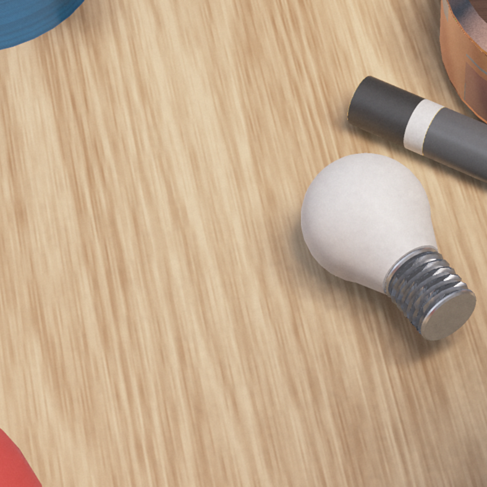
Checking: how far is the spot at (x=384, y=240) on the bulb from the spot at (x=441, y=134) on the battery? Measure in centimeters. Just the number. 5
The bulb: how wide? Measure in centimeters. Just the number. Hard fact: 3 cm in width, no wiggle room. 3
